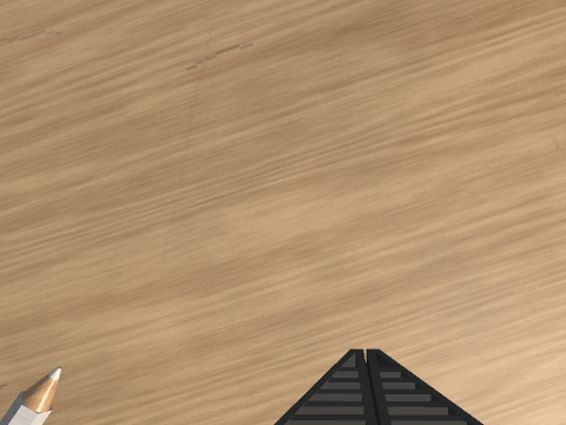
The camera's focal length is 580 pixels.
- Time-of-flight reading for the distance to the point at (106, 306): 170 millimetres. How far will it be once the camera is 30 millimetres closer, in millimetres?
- 140 millimetres.
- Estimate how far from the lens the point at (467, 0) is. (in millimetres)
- 150 millimetres.
